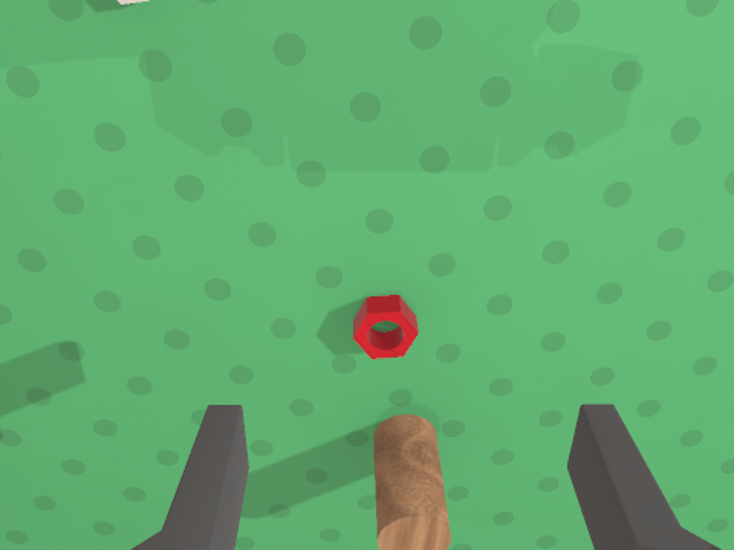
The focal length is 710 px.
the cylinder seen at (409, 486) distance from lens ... 24.2 centimetres
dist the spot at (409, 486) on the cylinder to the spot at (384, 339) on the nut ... 5.1 centimetres
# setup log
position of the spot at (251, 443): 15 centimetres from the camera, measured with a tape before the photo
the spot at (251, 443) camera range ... 15 centimetres
